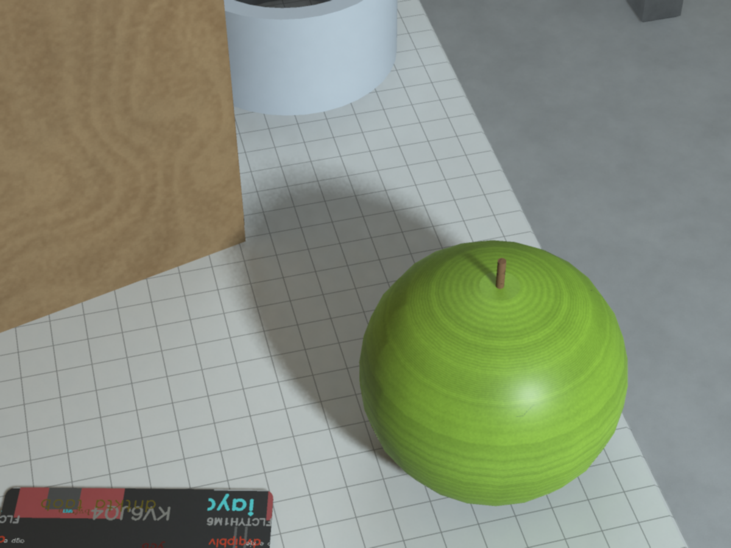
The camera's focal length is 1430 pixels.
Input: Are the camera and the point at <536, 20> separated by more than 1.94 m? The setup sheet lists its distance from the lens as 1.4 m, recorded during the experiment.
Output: no
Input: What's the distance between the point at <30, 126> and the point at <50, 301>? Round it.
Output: 0.06 m
